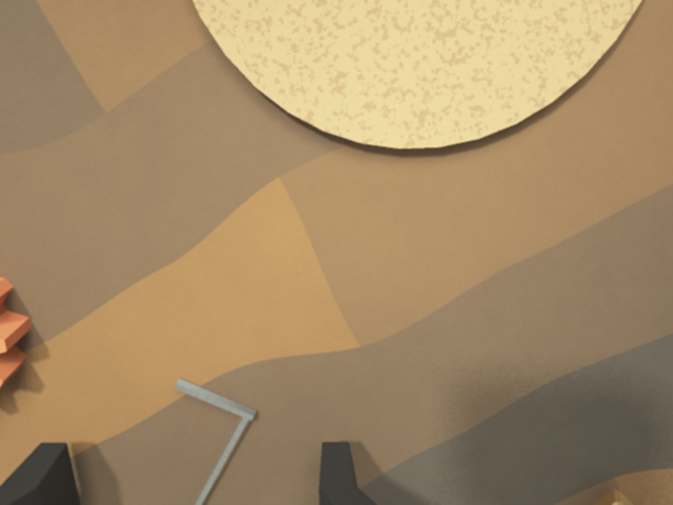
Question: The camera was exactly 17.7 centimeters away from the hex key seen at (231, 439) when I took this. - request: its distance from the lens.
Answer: 17.7 centimeters

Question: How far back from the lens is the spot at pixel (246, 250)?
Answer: 15.9 centimeters

